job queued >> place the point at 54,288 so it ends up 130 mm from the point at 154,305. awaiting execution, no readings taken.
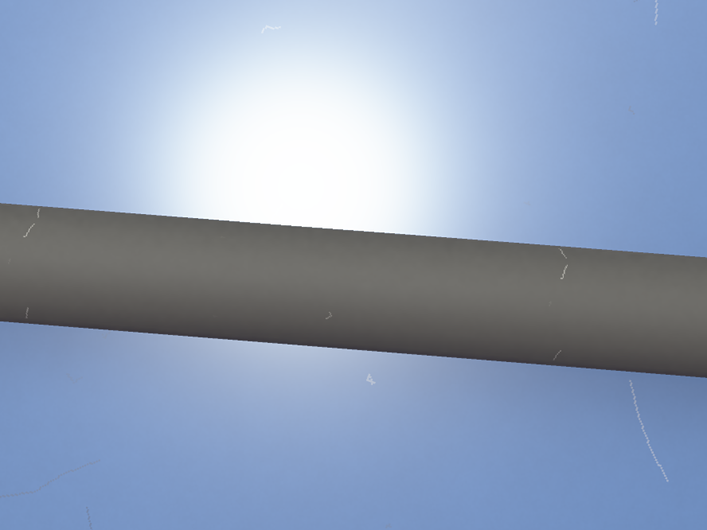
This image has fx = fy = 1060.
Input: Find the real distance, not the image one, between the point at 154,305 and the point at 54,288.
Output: 20 mm.
